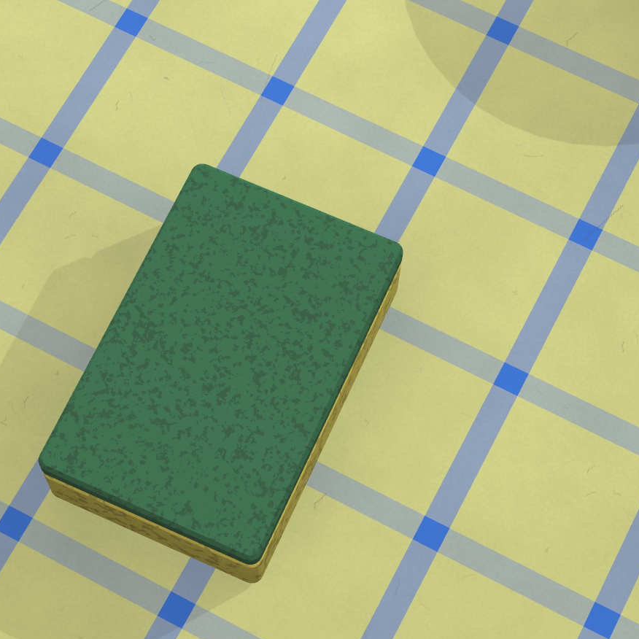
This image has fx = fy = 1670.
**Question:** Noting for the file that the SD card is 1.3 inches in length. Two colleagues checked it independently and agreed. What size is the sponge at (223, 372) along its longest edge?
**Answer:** 3.7 inches

